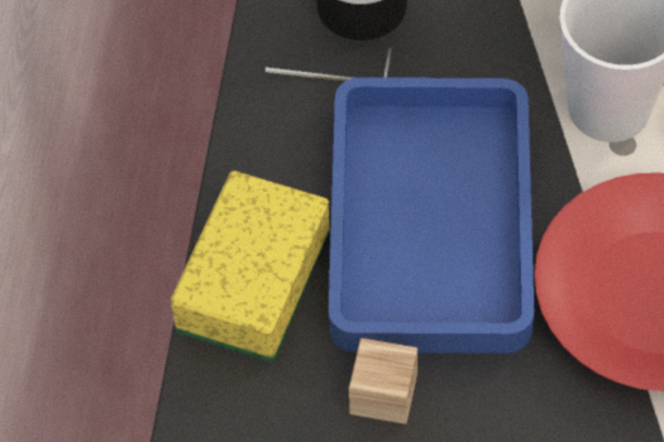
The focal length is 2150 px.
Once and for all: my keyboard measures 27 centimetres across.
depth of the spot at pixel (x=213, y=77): 203 centimetres
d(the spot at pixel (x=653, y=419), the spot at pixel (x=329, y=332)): 20 centimetres
